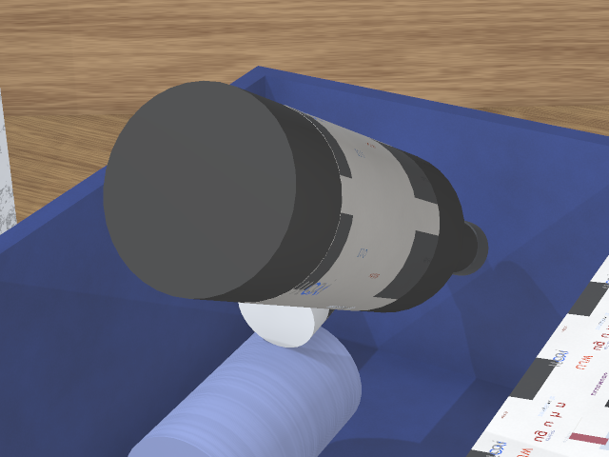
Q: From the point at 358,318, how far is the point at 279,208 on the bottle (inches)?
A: 15.4 inches
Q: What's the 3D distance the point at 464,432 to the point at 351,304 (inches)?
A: 9 inches
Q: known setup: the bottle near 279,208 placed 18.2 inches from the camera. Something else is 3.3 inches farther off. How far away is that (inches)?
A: 21.5 inches
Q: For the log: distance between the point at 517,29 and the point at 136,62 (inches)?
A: 37.4 inches
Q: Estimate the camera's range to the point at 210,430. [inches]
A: 24.1 inches
